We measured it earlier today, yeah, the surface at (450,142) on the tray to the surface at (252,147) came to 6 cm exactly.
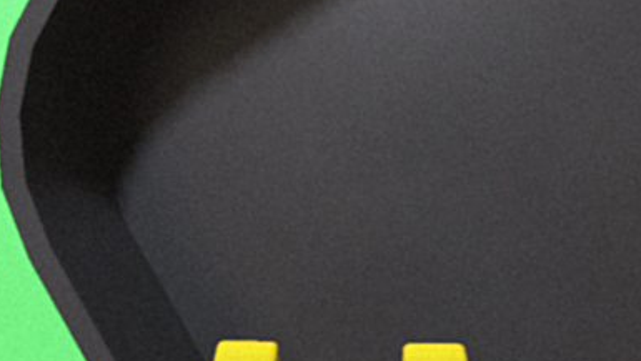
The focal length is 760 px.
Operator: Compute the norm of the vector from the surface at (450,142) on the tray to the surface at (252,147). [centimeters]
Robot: 6 cm.
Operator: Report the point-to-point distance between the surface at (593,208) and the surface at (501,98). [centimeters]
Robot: 4 cm.
